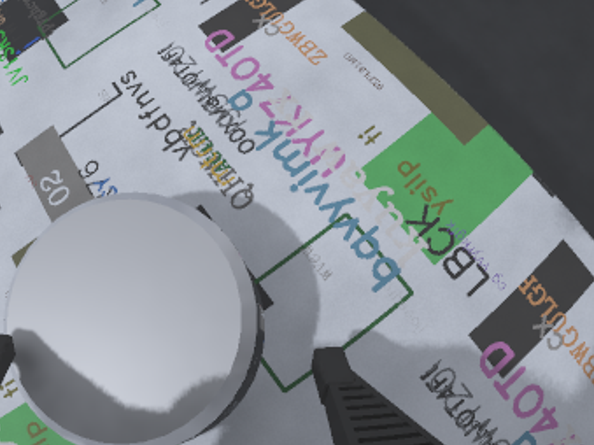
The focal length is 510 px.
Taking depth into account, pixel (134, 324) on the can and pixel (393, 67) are 14.6 centimetres apart.
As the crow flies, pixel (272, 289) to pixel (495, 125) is 92.8 centimetres.
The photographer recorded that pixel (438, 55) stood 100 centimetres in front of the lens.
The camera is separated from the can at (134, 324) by 13.9 centimetres.
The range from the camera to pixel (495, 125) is 94.7 centimetres.
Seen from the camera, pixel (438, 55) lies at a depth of 100 centimetres.
